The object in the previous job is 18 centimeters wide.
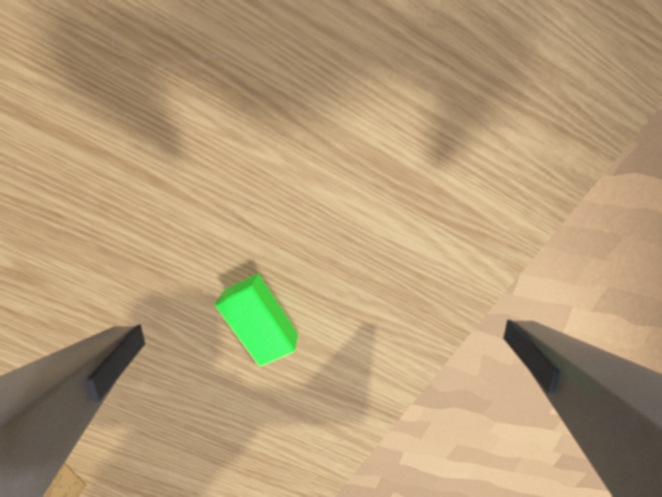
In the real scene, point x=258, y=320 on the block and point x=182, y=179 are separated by 7.2 centimeters, point to point.
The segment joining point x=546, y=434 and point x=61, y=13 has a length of 31.3 centimeters.
